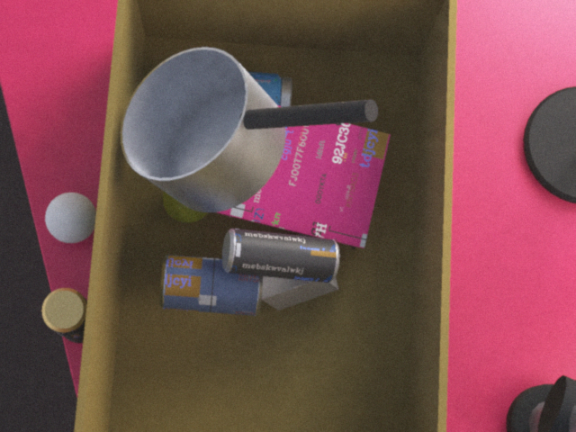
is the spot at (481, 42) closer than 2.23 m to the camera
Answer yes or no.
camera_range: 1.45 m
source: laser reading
yes
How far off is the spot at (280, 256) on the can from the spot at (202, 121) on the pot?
0.19 m
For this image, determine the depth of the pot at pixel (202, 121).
1.27 m
